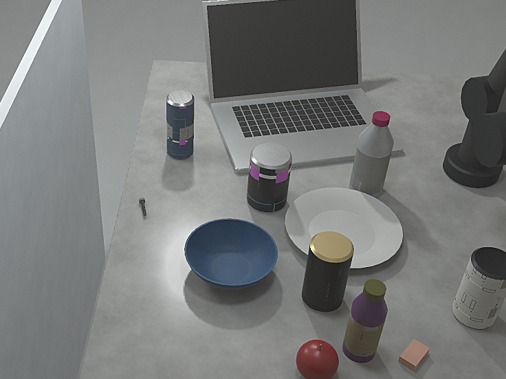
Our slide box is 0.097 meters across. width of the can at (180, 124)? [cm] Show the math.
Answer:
Distance from the camera ~ 138.0 cm
Opposite edges: (166, 125), (193, 125)
Size in the image = 193 - 166 = 27 px
Focal length ~ 720 px
Physical size = distance from the camera * size in the image / focal length = 138.0 * 27 / 720 = 5.2 cm
